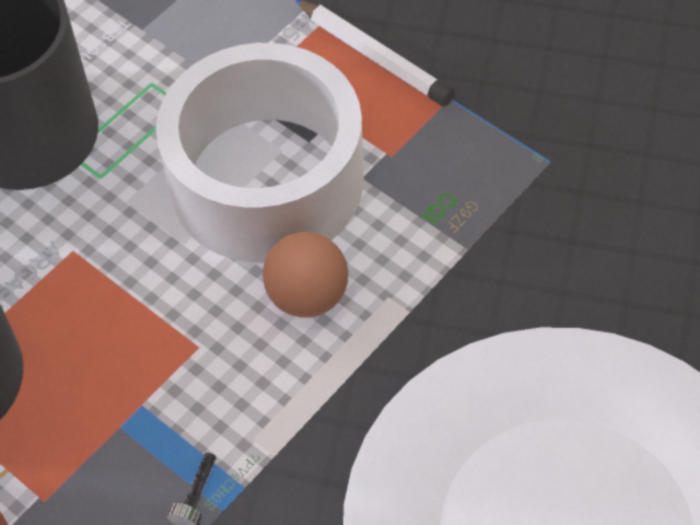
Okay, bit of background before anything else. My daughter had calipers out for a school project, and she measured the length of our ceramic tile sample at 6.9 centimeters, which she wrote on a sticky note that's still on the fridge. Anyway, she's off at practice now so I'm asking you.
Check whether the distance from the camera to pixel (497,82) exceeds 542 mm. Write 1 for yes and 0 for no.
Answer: 1
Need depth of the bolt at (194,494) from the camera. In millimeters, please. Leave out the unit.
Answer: 648
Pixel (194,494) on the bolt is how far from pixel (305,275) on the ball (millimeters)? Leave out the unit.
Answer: 109
